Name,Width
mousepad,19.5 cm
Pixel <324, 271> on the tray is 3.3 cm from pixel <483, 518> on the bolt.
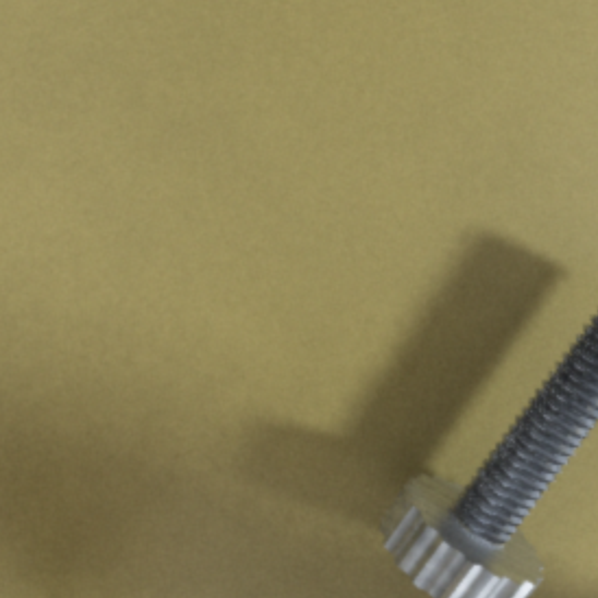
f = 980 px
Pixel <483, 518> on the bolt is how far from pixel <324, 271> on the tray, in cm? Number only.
3.3
